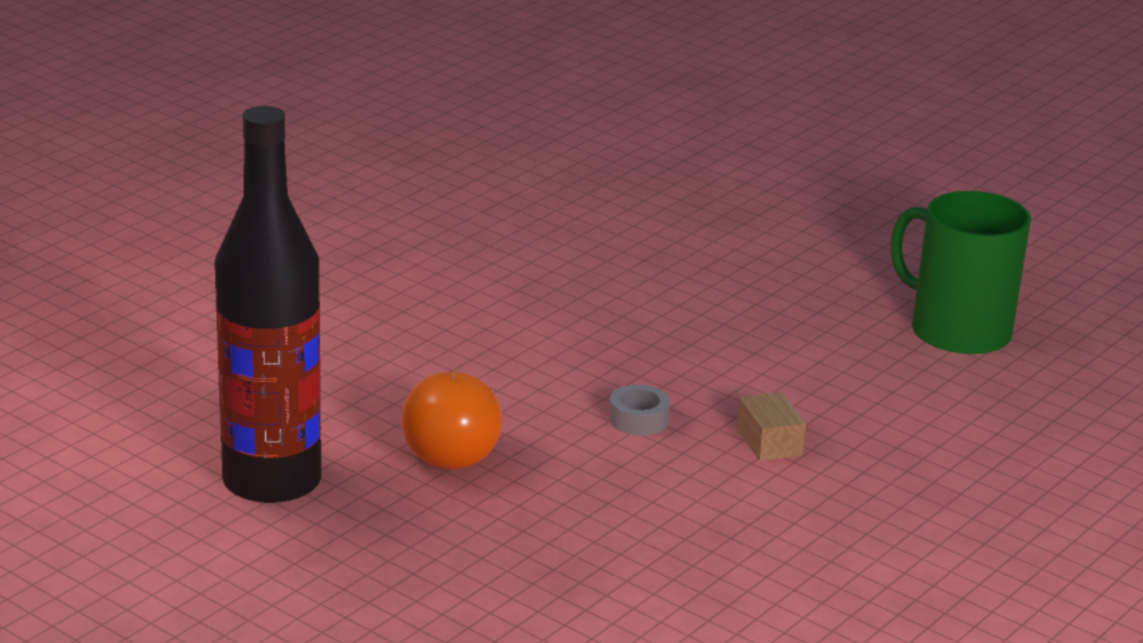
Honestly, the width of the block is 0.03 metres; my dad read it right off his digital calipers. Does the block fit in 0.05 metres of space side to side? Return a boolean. true
